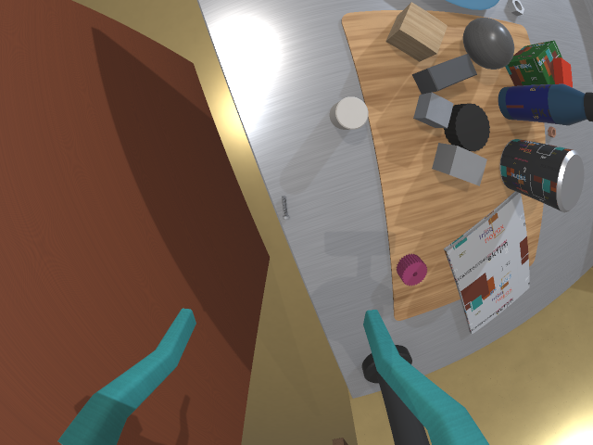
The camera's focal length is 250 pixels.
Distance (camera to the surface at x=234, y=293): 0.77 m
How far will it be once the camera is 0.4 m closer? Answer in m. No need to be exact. 0.37 m.
